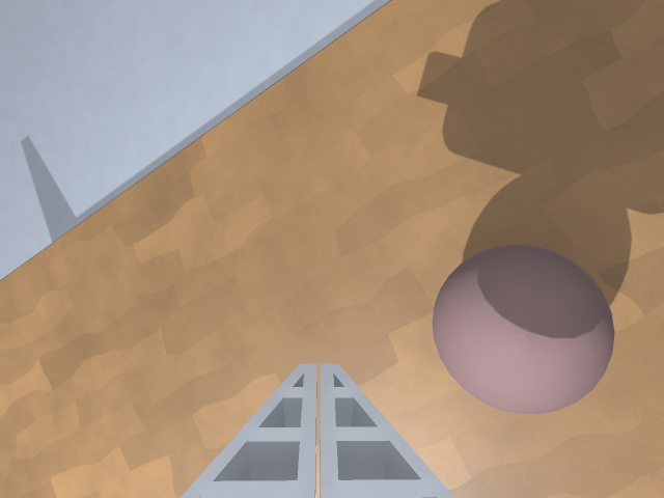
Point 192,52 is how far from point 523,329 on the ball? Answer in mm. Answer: 1331
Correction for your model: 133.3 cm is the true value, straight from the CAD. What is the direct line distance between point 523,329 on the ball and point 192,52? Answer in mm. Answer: 1333
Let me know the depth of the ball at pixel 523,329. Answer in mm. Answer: 144
